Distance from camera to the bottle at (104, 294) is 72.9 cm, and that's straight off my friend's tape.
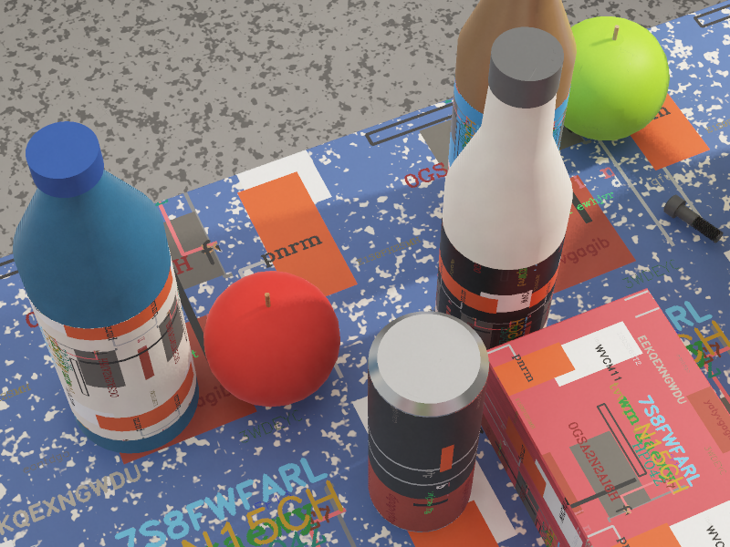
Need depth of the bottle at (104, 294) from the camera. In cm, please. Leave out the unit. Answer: 72.9
